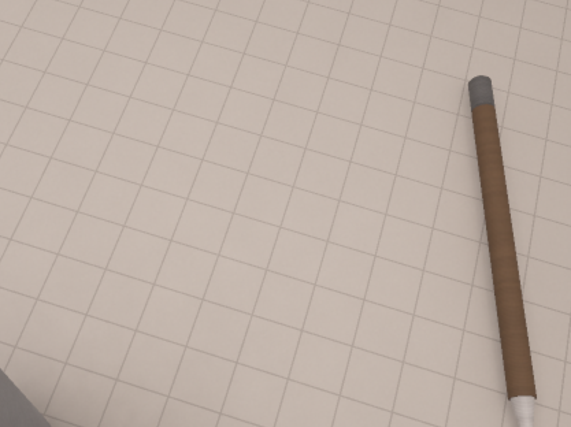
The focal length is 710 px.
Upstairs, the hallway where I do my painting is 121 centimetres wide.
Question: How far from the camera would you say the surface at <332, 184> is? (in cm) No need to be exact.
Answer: Along the camera's viewing axis, the surface at <332, 184> is 26 centimetres out.

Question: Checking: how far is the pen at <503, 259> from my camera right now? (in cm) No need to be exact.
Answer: The pen at <503, 259> sits 24 centimetres from the camera.

